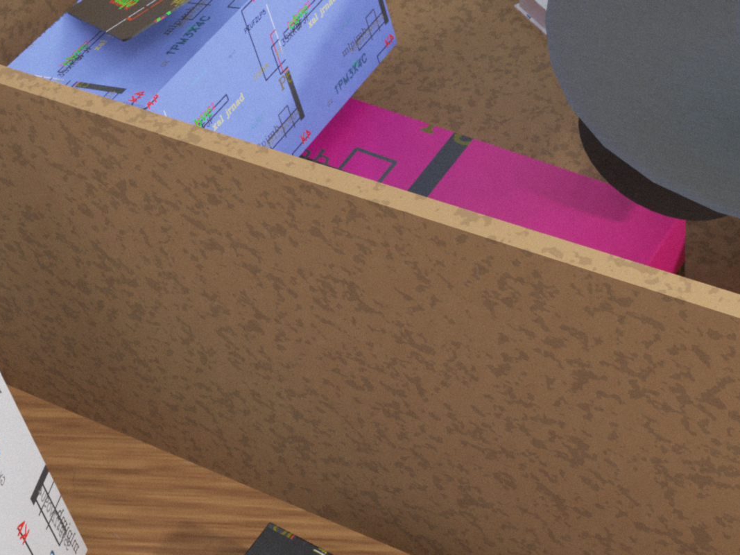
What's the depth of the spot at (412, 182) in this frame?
577 mm
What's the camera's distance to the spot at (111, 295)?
498 mm
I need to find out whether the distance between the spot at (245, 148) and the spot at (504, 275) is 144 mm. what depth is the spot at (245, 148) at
410 mm
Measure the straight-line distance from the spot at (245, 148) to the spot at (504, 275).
76 mm
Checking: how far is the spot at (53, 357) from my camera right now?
554 mm
